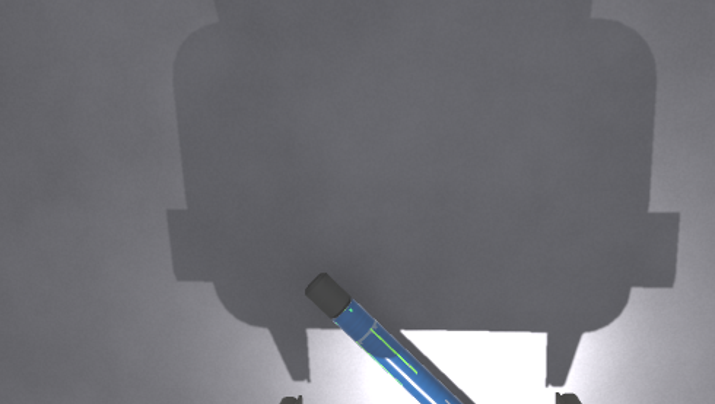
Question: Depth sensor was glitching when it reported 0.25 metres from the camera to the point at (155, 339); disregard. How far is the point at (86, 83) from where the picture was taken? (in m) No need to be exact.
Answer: 0.17

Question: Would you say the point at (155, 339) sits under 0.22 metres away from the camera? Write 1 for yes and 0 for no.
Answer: 1

